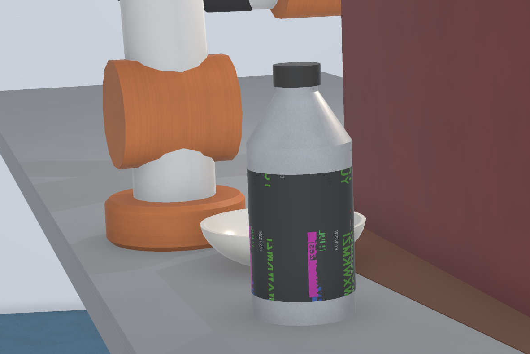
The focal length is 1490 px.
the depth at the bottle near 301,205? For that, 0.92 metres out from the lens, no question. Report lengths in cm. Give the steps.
Depth = 92.0 cm (given)
There's nothing to calculate: the depth is 92.0 cm.
